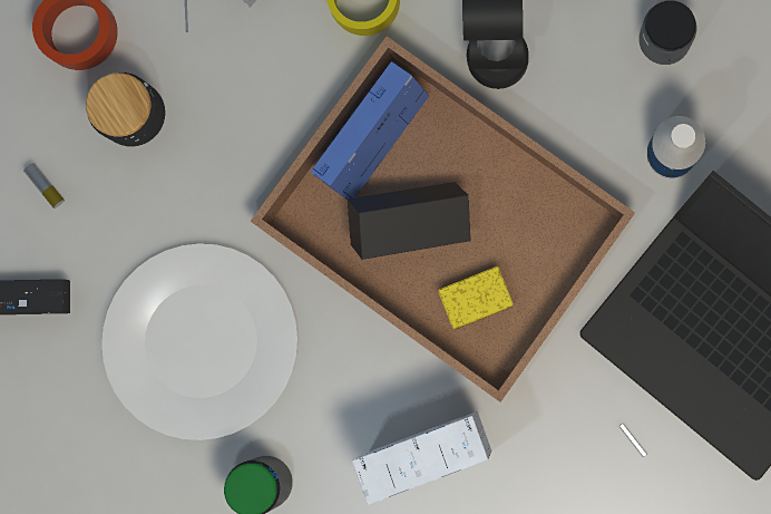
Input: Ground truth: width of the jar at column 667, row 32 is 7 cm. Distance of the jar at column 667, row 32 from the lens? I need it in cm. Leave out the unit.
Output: 237
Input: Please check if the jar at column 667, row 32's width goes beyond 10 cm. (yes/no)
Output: No.
